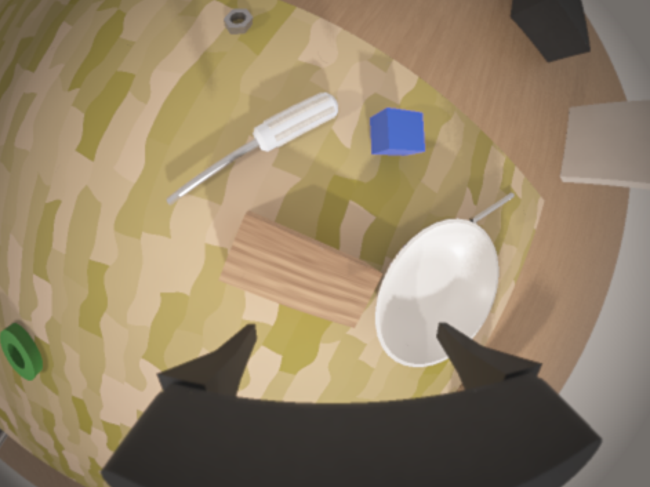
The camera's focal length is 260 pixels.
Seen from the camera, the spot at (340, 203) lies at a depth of 19 centimeters.
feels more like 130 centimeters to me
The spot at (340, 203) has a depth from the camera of 19 centimeters.
